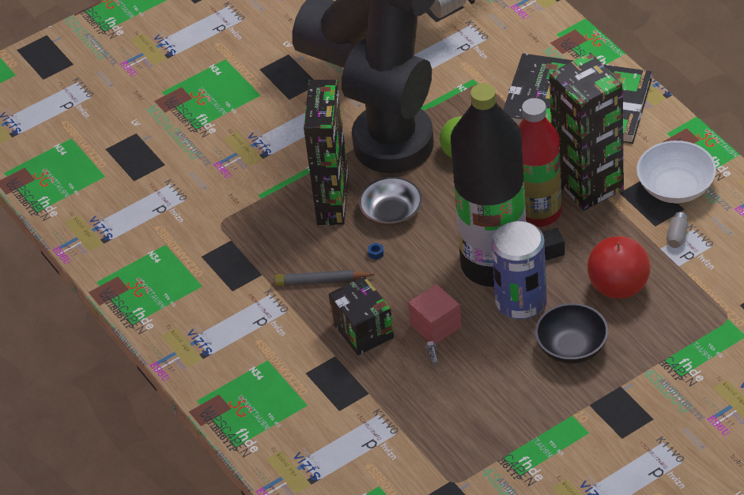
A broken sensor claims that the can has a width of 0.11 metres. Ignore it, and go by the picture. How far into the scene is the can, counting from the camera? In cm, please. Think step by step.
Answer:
Real size ≈ 6.4 cm
Opposite edges: (493, 271), (545, 269)
Apparent size = sqrt((545 - 493)^2 + (271 - 269)^2) = 52 px
Focal length ≈ 2610 px
Distance = focal length * real size / apparent size = 2610 * 6.4 / 52 = 321.2 cm
